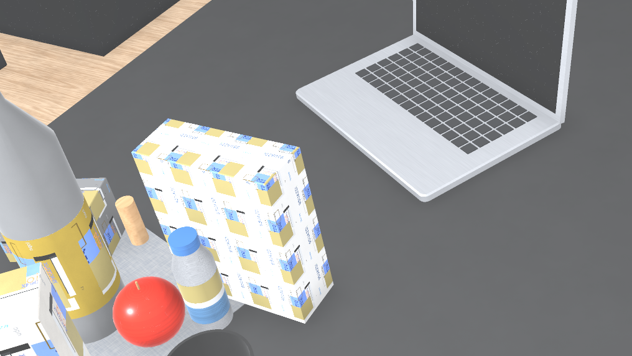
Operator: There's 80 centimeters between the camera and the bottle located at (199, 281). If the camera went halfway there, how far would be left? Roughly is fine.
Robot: 40 centimeters
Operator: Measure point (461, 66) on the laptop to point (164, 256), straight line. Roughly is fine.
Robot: approximately 44 centimeters
